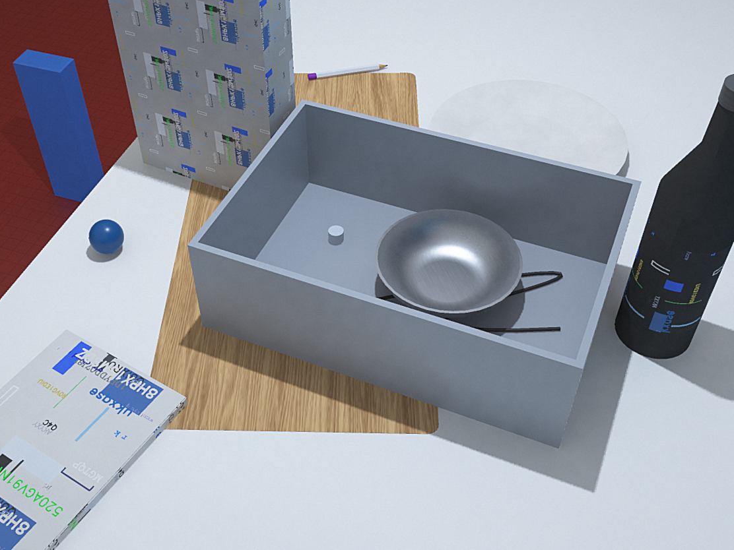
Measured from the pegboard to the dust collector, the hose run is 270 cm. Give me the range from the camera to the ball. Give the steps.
Physical size ≈ 3.9 cm
Edges: (88, 236), (123, 236)
Size in pixels = 123 - 88 = 35 px
Focal length ≈ 890 px
Depth = focal length × physical size / size in pixels = 890 × 3.9 / 35 = 99.2 cm
